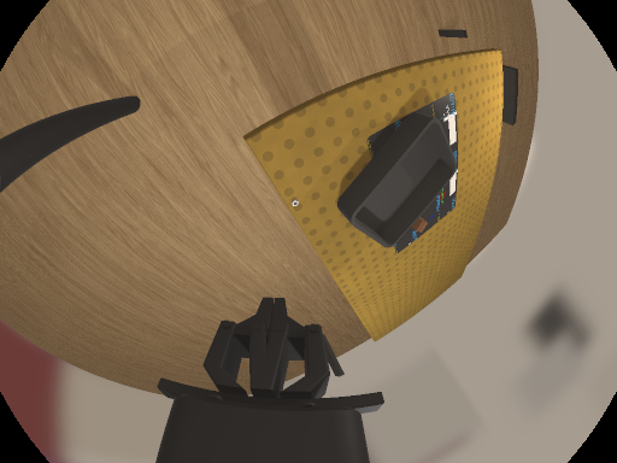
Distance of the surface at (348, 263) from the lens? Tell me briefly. Depth: 513 millimetres.
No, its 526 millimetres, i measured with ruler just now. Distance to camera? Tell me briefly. Depth: 526 millimetres.
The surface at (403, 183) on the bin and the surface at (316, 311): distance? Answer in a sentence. I get 2266 millimetres.
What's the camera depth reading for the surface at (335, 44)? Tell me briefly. Depth: 853 millimetres.
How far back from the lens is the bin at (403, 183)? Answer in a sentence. It's 425 millimetres away.
